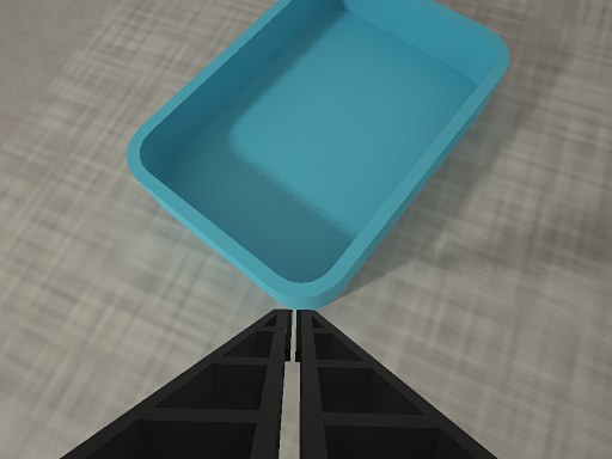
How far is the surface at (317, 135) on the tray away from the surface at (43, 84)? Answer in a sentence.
It's about 1288 millimetres.
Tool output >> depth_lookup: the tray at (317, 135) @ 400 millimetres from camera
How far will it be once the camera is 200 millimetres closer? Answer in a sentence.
That would be 200 millimetres.
